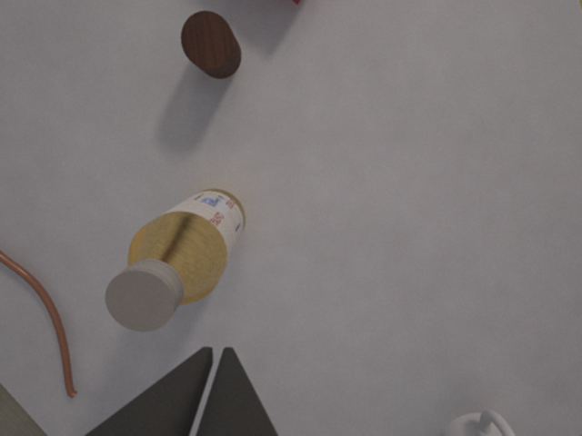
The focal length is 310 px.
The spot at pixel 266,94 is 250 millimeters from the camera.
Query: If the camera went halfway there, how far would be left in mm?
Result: 125
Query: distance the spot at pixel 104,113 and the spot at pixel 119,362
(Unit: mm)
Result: 240
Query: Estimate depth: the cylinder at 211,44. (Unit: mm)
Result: 208
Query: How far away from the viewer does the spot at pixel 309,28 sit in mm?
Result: 238
